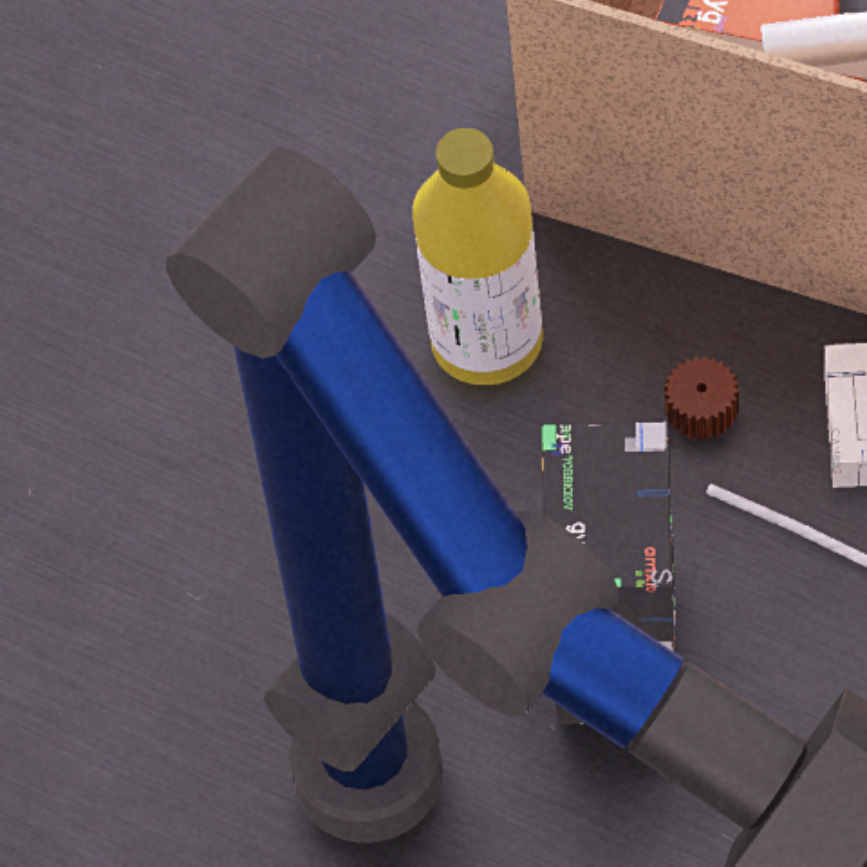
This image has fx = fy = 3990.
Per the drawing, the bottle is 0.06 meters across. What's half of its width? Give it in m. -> 0.03
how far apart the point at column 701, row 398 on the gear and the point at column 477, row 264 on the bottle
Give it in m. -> 0.16
